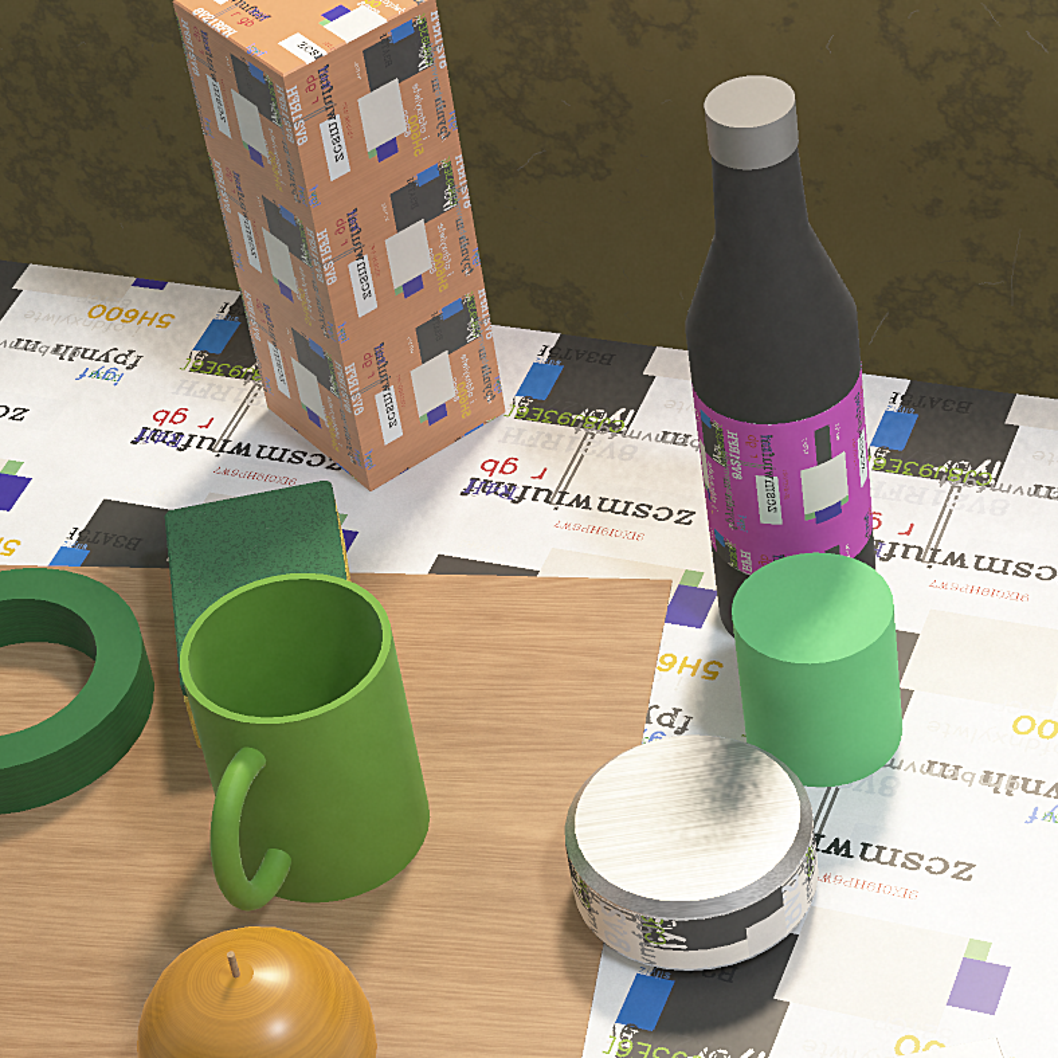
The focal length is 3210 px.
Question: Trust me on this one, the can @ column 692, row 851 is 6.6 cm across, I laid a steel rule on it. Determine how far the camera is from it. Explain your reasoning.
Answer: True size = 6.6 cm (as stated)
Opposite edges: (570, 864), (814, 840)
Size in the image = √((814 − 570)² + (864 − 840)²) = 245 px
Distance = focal length × true size ÷ size in the image = 3210 × 6.6 ÷ 245 = 86.5 cm
